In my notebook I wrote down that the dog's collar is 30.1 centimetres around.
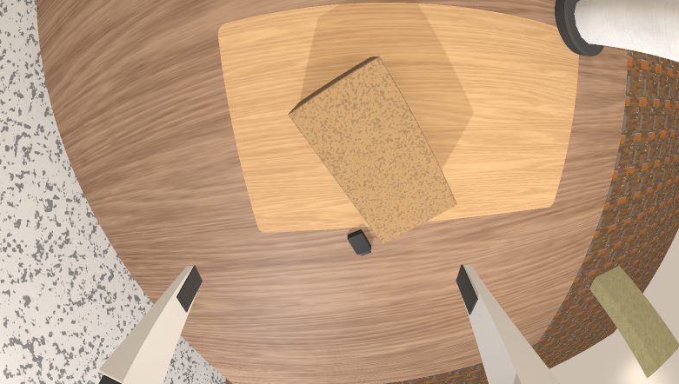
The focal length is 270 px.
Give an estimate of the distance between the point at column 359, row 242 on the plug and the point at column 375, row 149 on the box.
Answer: About 14.8 centimetres
